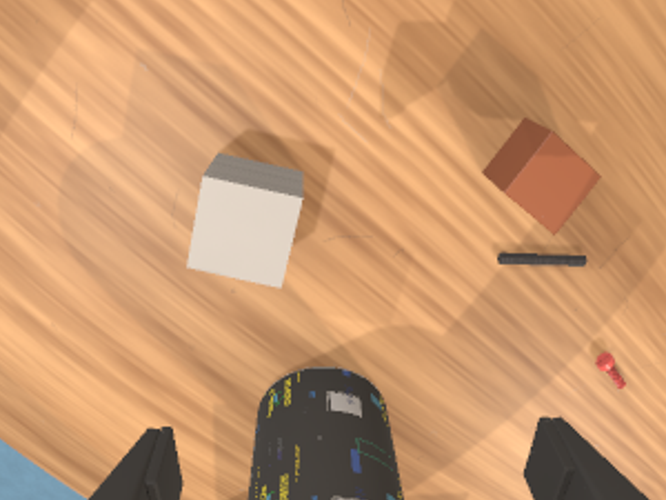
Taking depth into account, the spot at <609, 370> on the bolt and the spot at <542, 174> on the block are 15.2 cm apart.
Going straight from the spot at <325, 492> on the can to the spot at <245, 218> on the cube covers 11.7 cm.
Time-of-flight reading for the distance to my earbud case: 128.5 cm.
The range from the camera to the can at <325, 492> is 22.1 cm.
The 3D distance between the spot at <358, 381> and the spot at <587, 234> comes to 14.6 cm.
